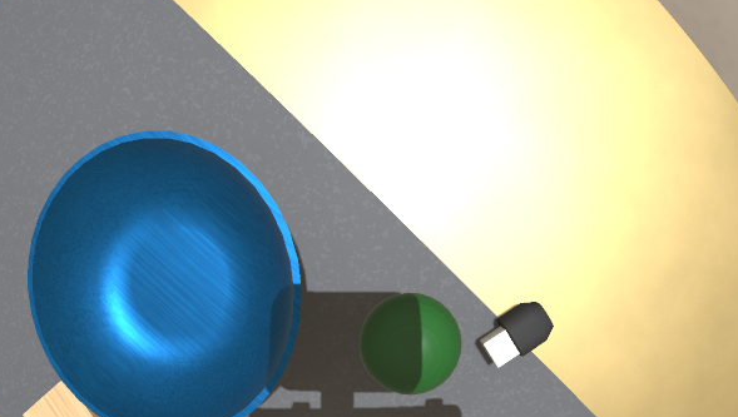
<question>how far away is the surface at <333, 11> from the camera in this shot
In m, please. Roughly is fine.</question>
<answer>0.24 m.</answer>
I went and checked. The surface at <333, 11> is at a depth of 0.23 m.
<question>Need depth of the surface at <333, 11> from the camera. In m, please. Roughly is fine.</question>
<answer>0.23 m.</answer>
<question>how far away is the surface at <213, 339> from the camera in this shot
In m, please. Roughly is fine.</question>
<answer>0.22 m.</answer>
